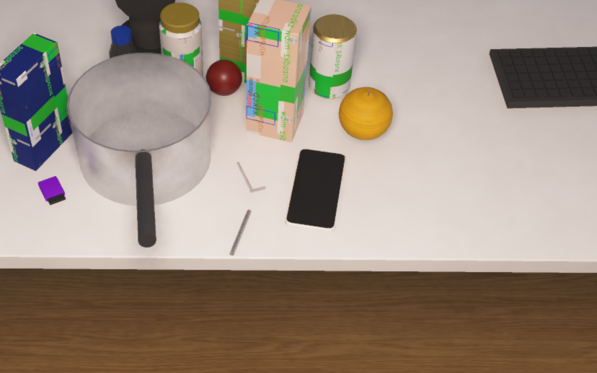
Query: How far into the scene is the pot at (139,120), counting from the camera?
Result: 1.43 meters or so.
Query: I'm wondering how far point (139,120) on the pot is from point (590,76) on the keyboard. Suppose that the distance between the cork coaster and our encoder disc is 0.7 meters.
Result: Approximately 0.72 meters.
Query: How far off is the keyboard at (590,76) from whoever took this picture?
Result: Its depth is about 1.52 meters.
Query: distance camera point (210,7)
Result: The camera is 1.62 meters from point (210,7).
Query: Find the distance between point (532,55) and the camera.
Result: I'd estimate 1.55 meters.
